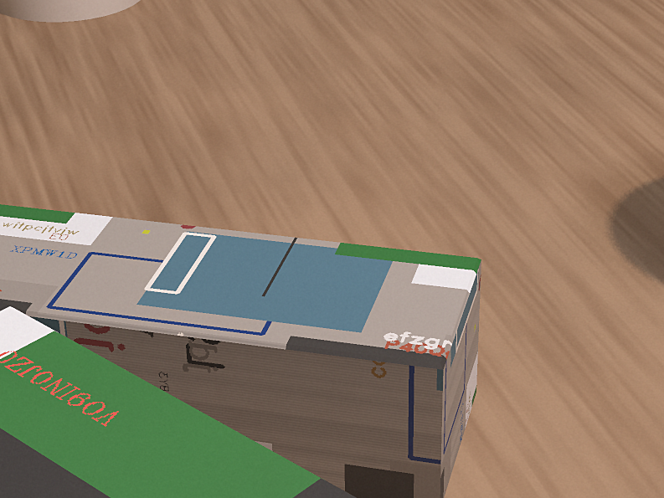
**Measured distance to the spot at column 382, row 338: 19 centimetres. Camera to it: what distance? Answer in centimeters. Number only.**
19

